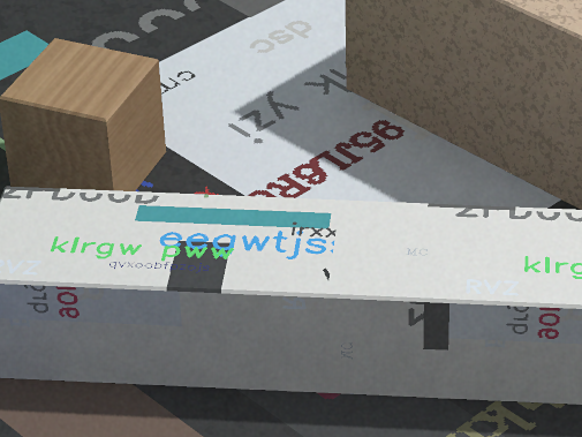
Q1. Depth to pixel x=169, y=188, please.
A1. 641 millimetres

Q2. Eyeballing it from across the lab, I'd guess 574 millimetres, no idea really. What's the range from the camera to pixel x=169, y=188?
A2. 641 millimetres

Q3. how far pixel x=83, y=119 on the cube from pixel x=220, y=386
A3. 101 millimetres

